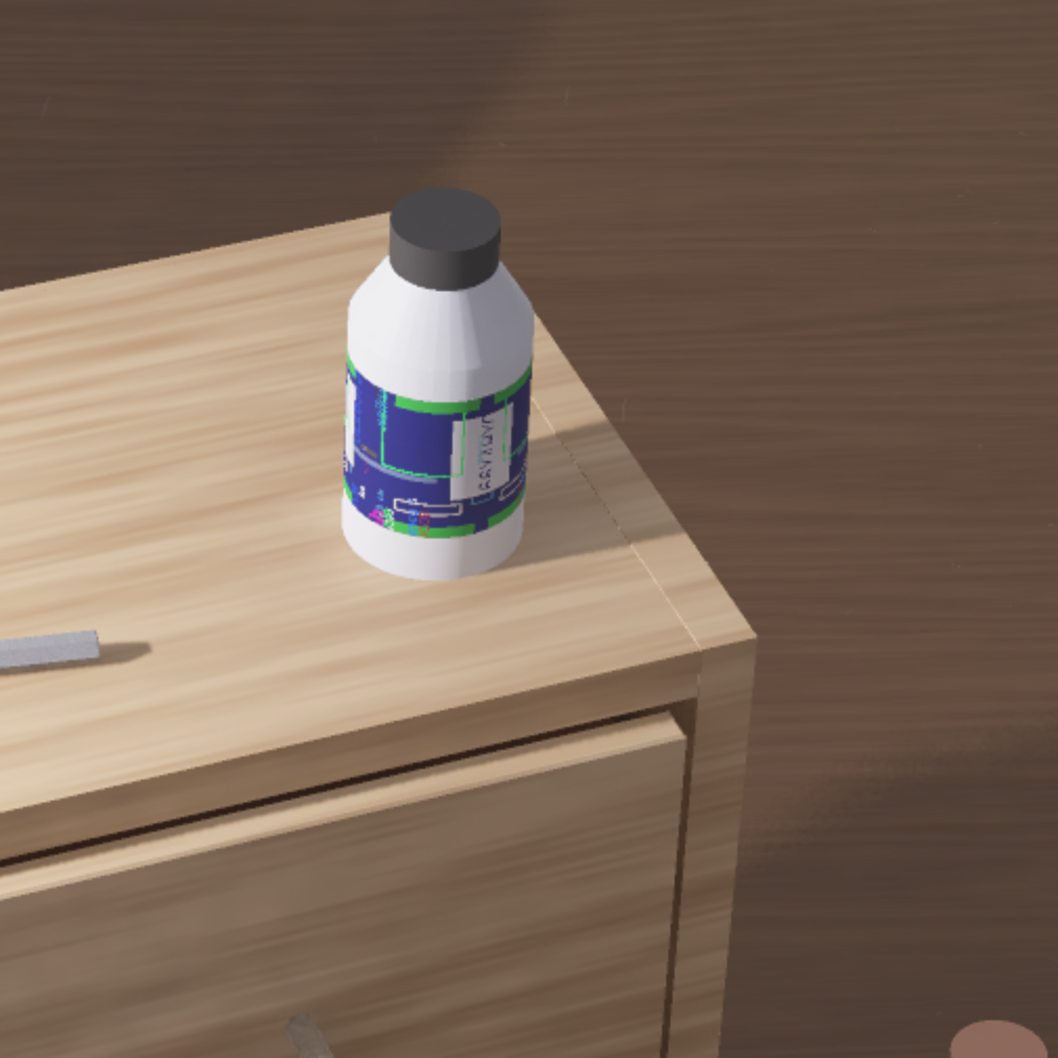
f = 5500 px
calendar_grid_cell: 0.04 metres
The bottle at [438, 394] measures 0.05 metres across.
